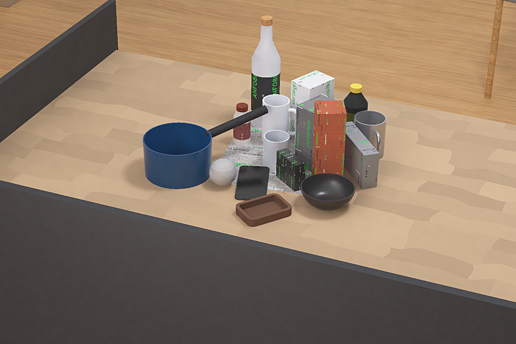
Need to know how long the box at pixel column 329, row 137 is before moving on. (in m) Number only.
0.18
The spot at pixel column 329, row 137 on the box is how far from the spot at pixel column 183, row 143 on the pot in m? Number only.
0.4
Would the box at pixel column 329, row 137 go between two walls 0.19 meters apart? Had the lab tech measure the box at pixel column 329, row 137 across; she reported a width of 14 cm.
yes
